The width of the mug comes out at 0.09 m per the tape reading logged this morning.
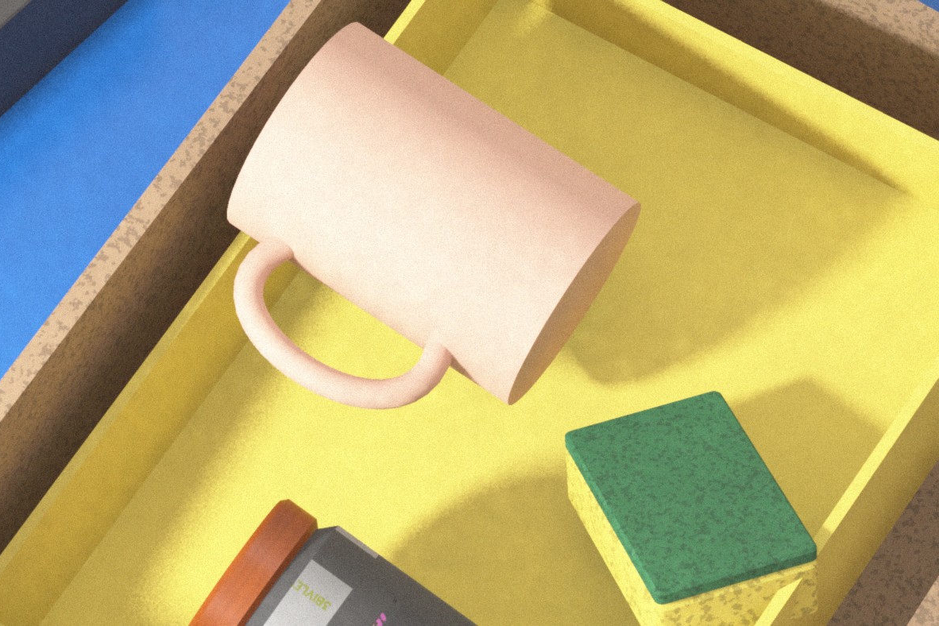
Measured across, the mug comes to 0.09 m.
